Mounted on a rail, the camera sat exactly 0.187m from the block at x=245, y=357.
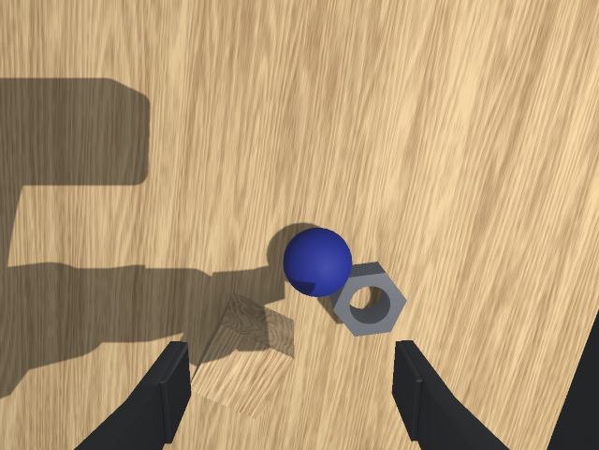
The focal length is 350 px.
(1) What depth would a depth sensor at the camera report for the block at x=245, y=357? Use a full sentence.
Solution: The distance between the lens and the block at x=245, y=357 is 0.187m.
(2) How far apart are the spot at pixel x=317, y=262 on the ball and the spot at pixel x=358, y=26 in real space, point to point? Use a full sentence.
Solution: The straight-line distance between the spot at pixel x=317, y=262 on the ball and the spot at pixel x=358, y=26 is 0.131m.
